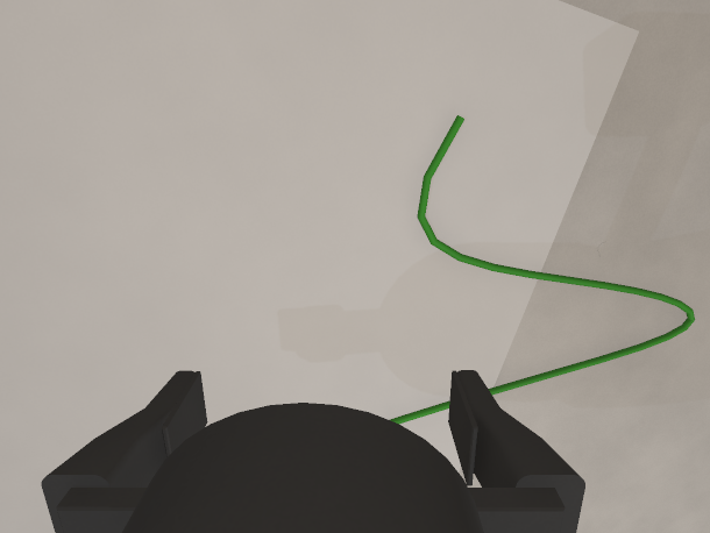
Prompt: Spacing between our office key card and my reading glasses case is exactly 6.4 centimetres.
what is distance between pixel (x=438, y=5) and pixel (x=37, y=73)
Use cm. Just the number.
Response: 13.5

